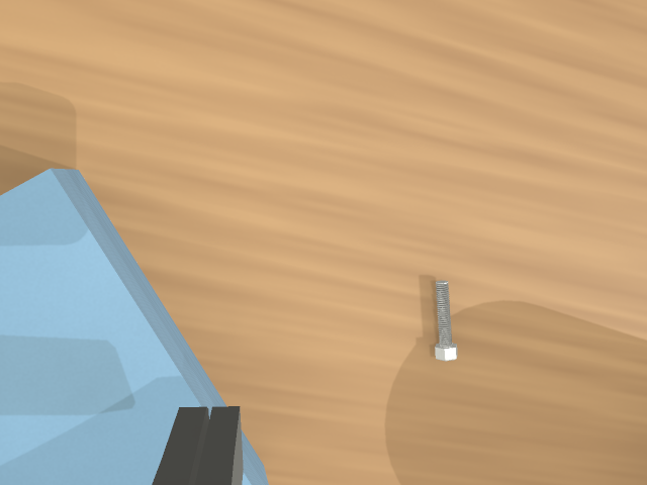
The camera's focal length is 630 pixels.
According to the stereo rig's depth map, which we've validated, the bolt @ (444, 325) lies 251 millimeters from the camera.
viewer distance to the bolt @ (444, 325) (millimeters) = 251
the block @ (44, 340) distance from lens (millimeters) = 181
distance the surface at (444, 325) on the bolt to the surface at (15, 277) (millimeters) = 157
